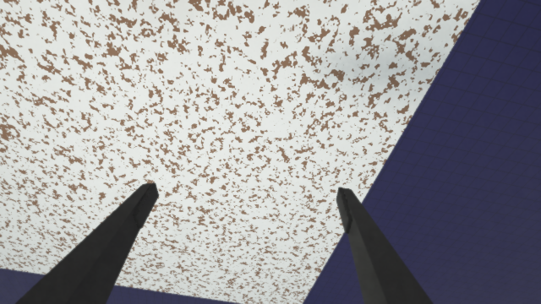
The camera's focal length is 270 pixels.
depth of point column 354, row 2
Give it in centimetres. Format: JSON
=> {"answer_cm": 26.2}
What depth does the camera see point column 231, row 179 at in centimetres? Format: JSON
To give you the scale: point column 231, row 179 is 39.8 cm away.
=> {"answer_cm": 39.8}
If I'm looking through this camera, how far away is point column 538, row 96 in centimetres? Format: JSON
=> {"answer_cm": 100.1}
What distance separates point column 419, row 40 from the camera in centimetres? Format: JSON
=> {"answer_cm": 28}
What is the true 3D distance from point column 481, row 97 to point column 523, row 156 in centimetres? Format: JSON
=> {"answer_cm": 39.7}
